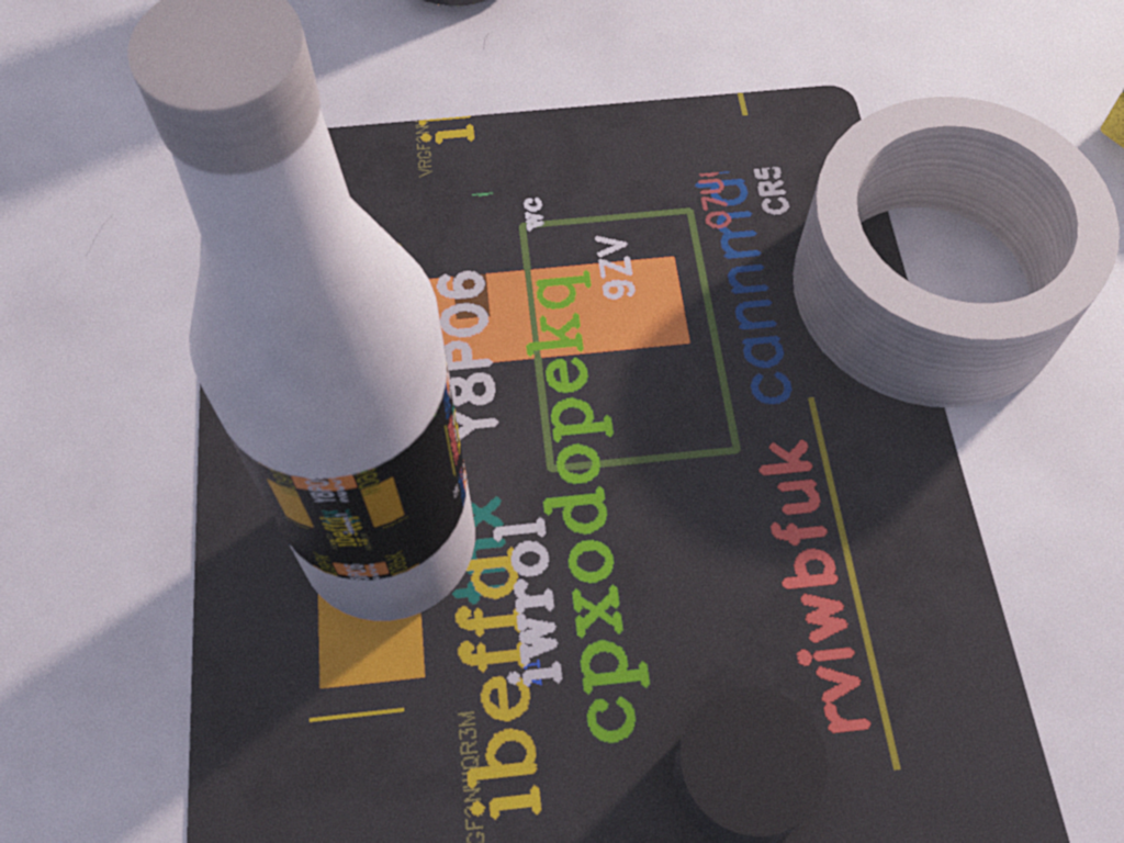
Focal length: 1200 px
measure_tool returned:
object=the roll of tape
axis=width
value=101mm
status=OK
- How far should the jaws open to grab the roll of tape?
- 101mm.
